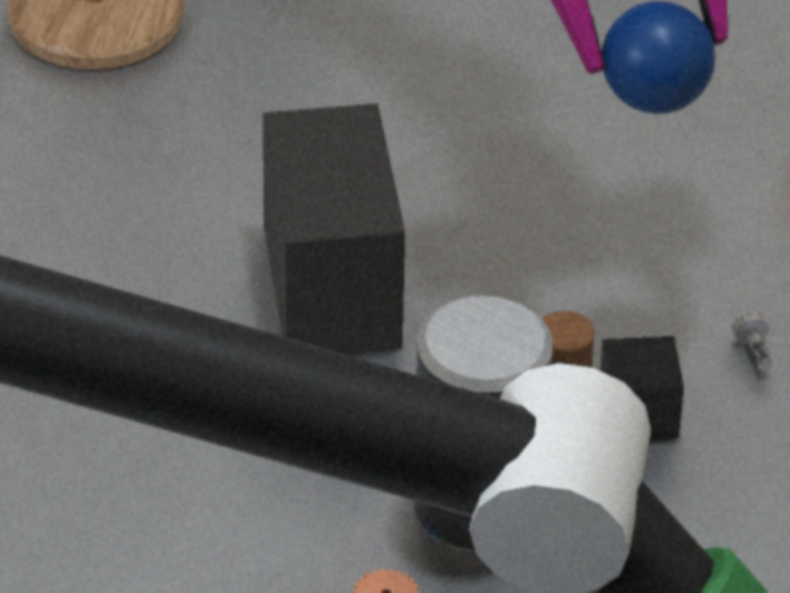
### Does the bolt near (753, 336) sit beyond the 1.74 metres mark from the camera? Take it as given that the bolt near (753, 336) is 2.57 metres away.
yes

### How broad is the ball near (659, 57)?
0.07 metres

